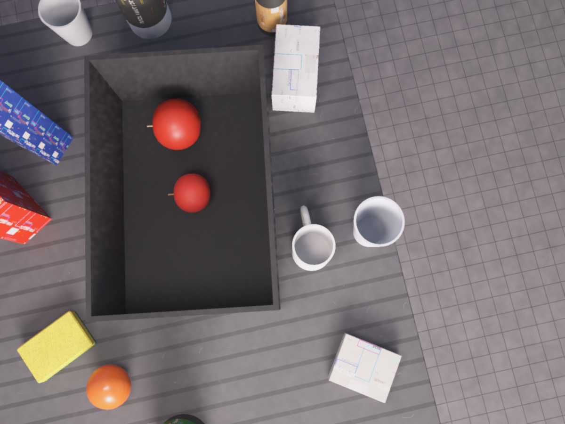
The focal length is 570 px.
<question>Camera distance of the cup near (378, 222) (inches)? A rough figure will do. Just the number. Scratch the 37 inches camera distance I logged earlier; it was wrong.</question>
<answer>38</answer>
